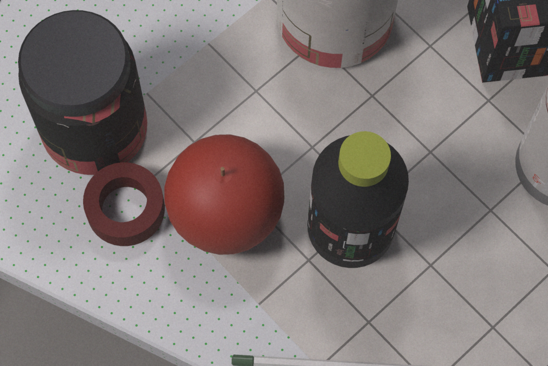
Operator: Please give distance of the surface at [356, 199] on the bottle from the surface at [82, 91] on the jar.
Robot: approximately 17.9 cm
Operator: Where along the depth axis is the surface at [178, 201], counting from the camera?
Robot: approximately 81.8 cm
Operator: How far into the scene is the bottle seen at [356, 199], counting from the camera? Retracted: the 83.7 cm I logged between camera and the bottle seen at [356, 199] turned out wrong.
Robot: approximately 77 cm
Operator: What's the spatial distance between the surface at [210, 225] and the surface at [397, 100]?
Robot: approximately 18.1 cm
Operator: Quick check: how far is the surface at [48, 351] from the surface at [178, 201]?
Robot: approximately 91.6 cm
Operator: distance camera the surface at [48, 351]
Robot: approximately 167.9 cm
